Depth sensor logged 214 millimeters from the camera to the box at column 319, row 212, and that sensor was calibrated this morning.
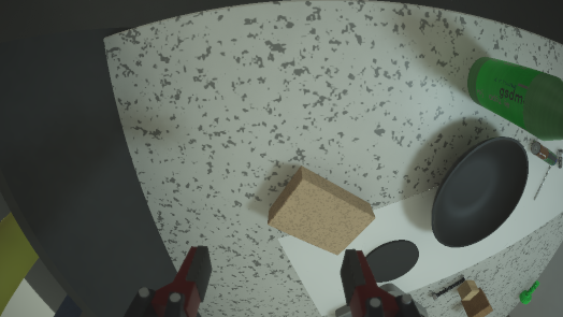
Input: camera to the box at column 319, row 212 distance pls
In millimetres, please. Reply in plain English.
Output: In camera coordinates, the box at column 319, row 212 has a depth of 214 millimeters.
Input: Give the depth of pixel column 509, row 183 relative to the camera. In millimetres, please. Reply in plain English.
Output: Along the camera's viewing axis, pixel column 509, row 183 is 208 millimeters out.
